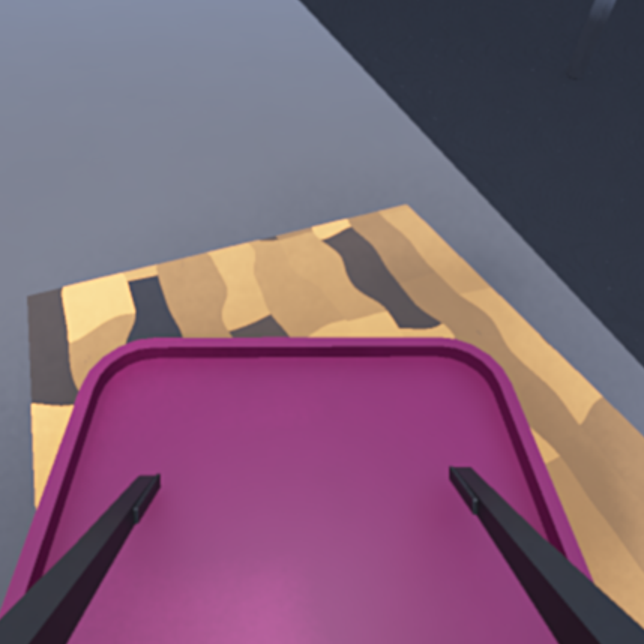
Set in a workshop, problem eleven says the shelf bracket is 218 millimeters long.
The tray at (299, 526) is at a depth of 154 millimeters.
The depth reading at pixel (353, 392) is 189 millimeters.
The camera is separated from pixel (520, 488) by 168 millimeters.
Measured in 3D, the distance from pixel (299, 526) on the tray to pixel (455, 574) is 49 millimeters.
